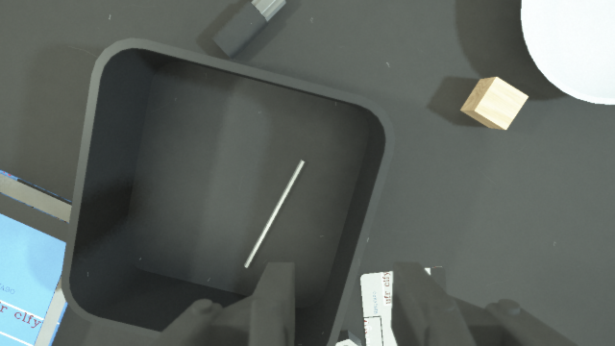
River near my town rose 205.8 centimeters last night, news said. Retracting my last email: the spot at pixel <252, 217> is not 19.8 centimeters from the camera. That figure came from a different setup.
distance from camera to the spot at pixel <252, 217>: 23.9 centimeters
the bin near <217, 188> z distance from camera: 23.6 centimeters
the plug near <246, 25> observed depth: 21 centimeters
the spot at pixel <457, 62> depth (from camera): 22.3 centimeters
